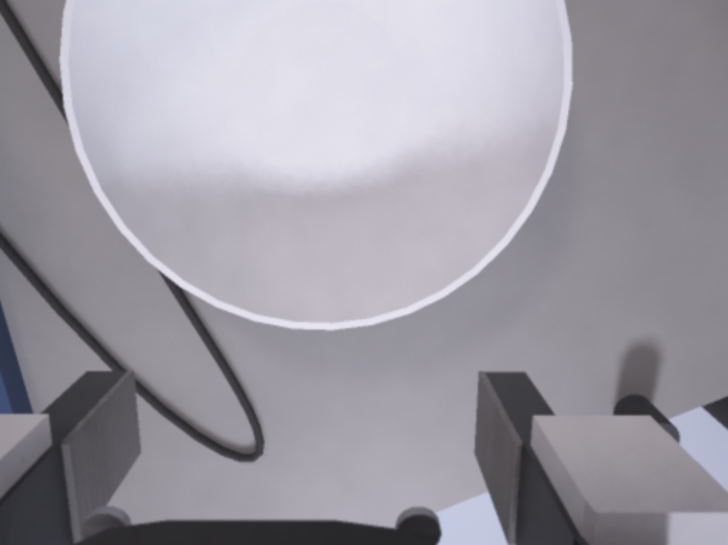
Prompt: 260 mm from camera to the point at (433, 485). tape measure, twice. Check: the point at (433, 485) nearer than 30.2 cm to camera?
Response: yep

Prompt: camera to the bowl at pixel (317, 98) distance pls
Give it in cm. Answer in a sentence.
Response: The bowl at pixel (317, 98) has a depth from the camera of 20.1 cm.

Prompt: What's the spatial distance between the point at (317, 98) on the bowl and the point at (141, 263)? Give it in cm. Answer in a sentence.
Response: The Euclidean distance from the point at (317, 98) on the bowl to the point at (141, 263) measures 9.6 cm.

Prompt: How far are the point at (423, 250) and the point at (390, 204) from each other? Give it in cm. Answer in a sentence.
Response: A straight line from the point at (423, 250) to the point at (390, 204) would be 2.3 cm long.

